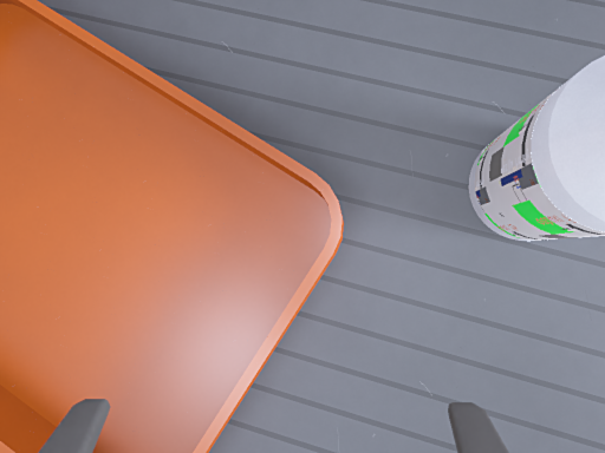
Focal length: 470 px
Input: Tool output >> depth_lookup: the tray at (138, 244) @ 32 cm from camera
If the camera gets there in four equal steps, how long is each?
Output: 8 cm
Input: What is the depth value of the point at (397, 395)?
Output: About 30 cm
